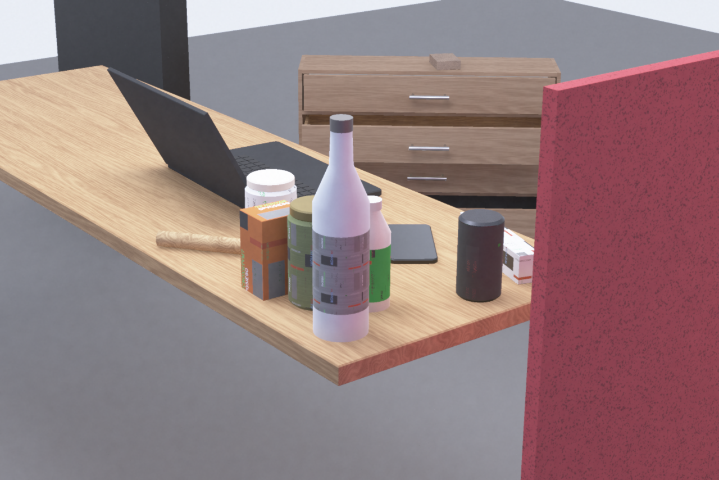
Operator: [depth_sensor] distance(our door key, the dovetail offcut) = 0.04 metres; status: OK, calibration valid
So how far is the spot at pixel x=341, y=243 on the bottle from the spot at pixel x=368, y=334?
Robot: 0.15 metres
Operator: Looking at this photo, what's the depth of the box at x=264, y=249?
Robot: 1.9 metres
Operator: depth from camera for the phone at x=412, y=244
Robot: 2.12 metres
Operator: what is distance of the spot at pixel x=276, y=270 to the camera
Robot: 1.92 metres
